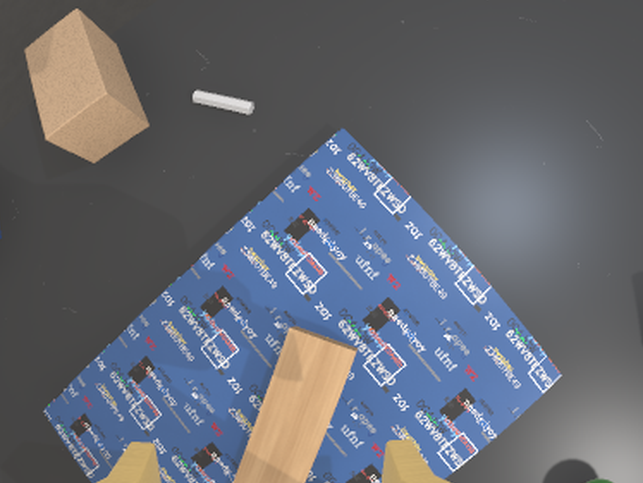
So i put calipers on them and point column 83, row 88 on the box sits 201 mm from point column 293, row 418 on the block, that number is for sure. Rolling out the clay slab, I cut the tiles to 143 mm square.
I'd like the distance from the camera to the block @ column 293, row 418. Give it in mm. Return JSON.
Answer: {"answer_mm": 191}
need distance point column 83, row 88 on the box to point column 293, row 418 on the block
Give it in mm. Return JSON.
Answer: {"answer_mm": 201}
